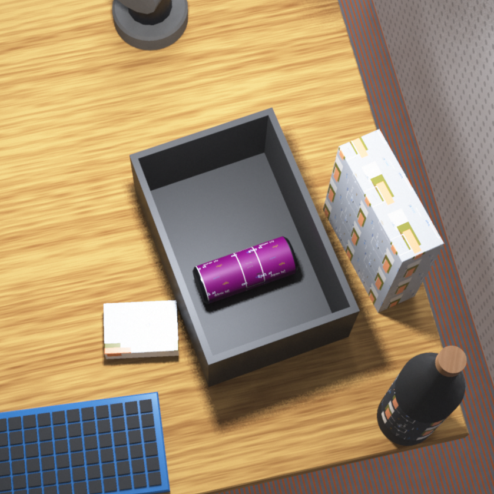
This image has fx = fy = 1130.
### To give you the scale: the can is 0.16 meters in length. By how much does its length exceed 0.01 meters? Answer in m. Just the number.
0.15

